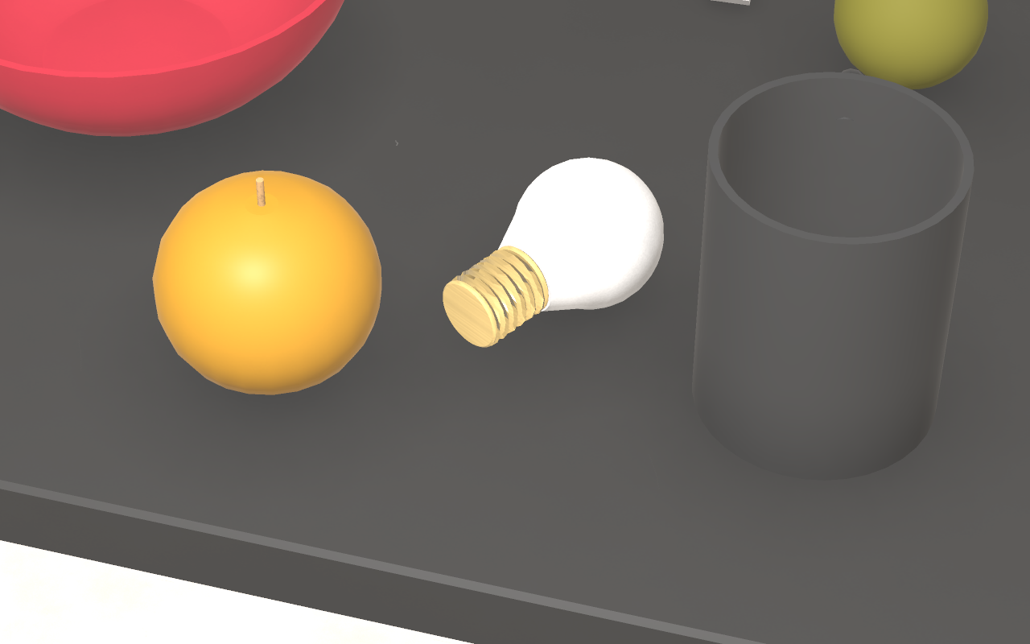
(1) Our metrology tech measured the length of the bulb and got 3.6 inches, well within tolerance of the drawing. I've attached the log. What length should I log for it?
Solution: 3.6 inches.
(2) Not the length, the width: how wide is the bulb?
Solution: Roughly 2.1 inches.
